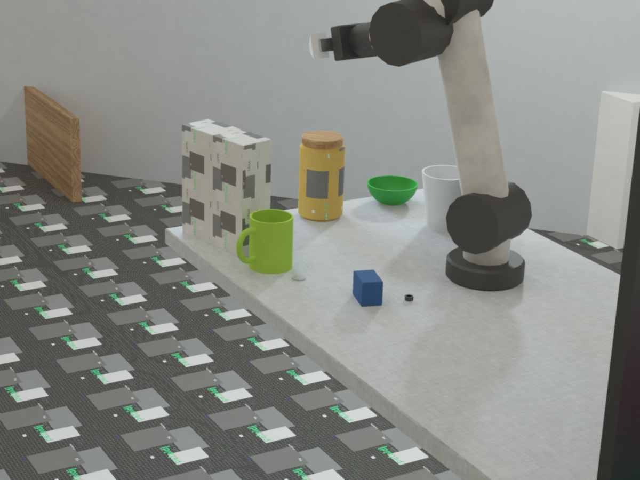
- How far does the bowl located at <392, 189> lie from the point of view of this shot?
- roughly 8.4 feet
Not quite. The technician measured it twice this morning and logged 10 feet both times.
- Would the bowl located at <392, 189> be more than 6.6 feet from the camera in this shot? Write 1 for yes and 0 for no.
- 1
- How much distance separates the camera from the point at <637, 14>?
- roughly 18.4 feet
